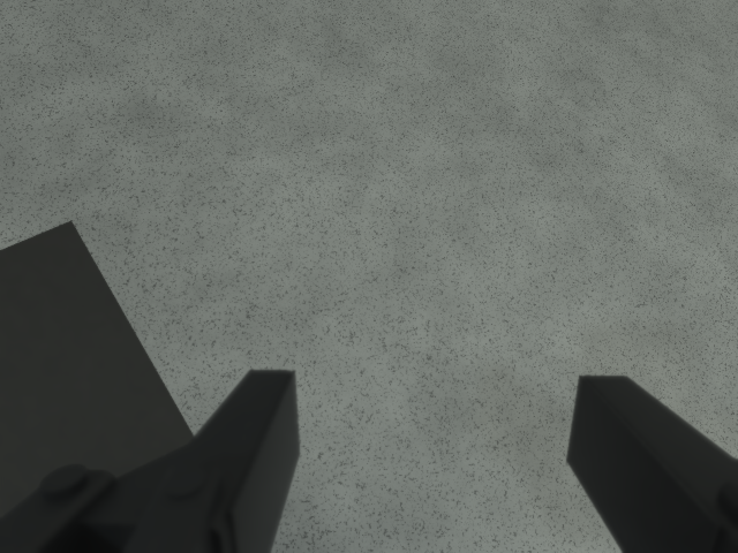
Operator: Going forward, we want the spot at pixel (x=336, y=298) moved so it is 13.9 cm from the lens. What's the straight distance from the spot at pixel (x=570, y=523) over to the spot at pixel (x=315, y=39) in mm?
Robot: 372
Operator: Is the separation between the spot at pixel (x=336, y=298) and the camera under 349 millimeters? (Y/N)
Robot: Y
